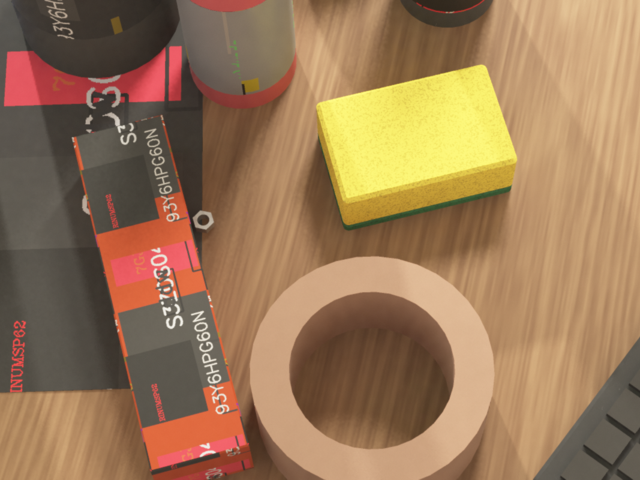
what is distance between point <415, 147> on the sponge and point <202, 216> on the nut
11.5 centimetres
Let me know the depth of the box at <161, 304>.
75.6 centimetres
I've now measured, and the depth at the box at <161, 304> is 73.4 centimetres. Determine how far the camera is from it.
73.4 centimetres
